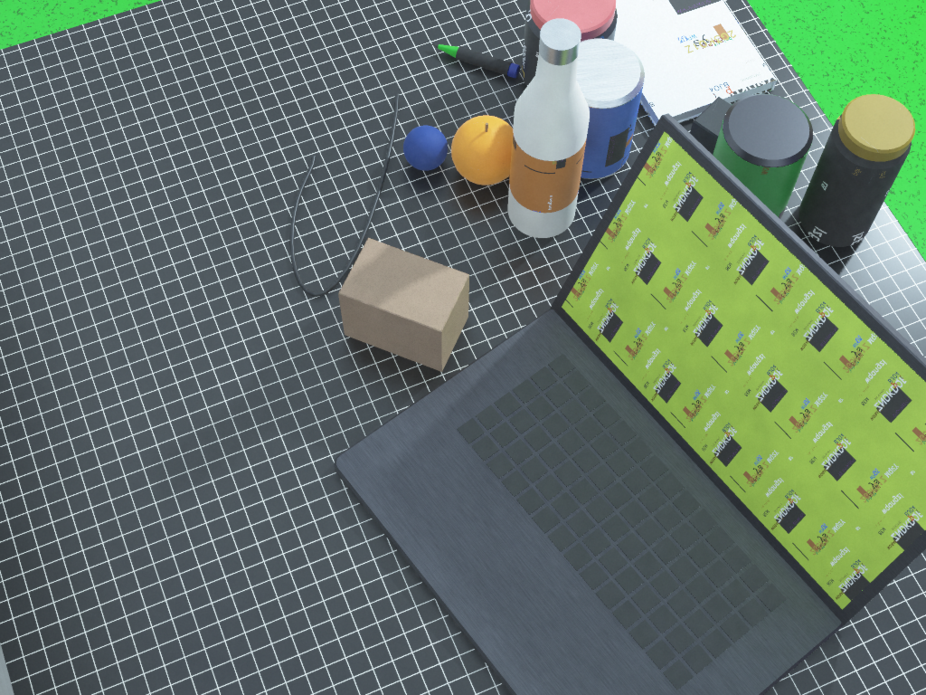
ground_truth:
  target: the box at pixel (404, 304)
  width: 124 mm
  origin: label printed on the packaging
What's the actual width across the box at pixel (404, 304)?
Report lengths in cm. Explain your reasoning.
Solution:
Actual size ≈ 12.4 cm (as stated)
There's nothing to calculate: the width is 12.4 cm.
